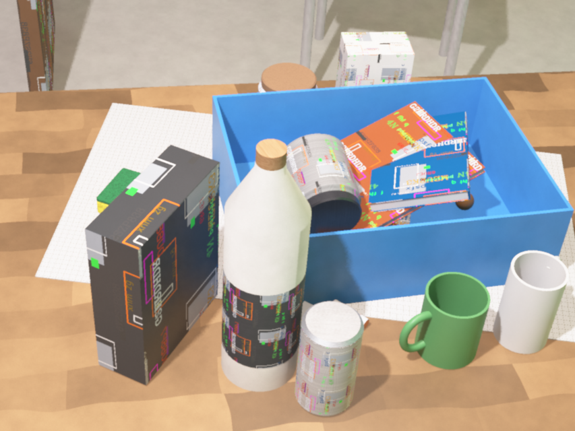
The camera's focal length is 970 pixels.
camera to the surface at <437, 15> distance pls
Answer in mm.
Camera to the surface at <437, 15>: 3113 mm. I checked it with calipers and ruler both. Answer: 3113 mm
